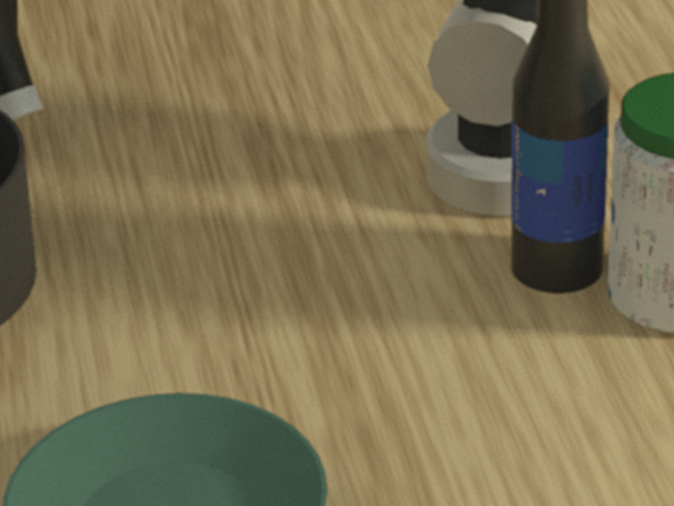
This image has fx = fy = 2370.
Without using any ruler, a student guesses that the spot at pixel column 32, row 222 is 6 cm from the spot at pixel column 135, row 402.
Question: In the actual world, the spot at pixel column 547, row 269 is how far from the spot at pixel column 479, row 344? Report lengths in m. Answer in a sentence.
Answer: The 3D distance between the spot at pixel column 547, row 269 and the spot at pixel column 479, row 344 comes to 0.07 meters.

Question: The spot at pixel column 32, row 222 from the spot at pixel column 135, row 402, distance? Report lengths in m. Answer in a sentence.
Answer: The vector from the spot at pixel column 32, row 222 to the spot at pixel column 135, row 402 has a length of 0.24 meters.

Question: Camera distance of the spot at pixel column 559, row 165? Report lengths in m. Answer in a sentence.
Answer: Along the camera's viewing axis, the spot at pixel column 559, row 165 is 1.45 meters out.

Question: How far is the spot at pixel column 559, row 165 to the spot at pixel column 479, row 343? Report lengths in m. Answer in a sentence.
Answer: In the real scene, the spot at pixel column 559, row 165 and the spot at pixel column 479, row 343 are separated by 0.12 meters, point to point.

